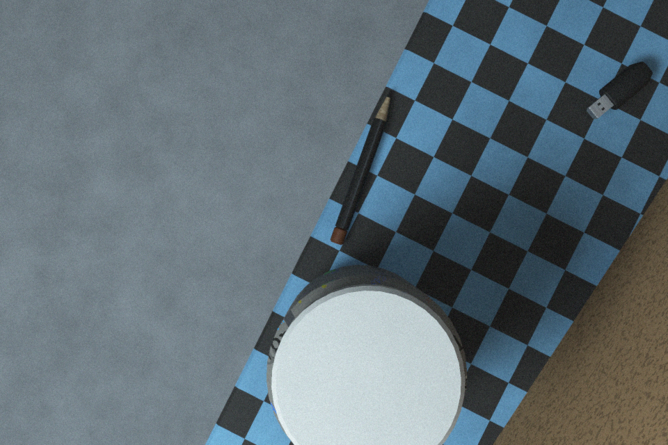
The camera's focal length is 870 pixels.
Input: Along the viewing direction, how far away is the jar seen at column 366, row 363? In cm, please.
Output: 36.6 cm
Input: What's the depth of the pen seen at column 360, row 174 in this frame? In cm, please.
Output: 49.2 cm
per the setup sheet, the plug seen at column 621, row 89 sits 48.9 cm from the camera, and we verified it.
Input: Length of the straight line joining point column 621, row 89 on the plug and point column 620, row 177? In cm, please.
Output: 5 cm
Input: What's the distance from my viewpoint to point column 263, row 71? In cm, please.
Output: 122.1 cm
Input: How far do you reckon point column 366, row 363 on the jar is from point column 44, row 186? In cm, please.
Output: 95.7 cm
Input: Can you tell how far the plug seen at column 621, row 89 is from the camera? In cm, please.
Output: 48.9 cm
